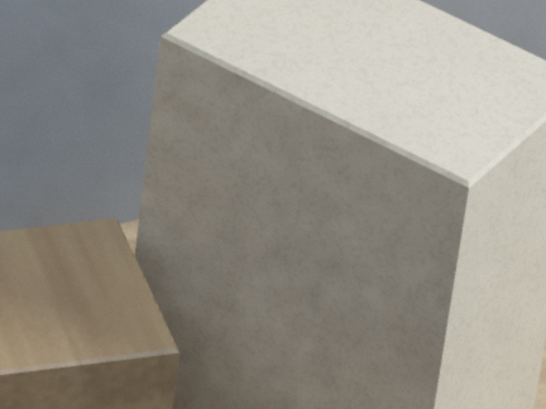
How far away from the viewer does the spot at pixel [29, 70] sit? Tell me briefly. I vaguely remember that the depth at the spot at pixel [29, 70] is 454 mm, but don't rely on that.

1244 mm or so.

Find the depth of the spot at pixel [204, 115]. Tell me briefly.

1192 mm.

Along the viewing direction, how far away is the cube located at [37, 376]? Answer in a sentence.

The cube located at [37, 376] sits about 1181 mm away.

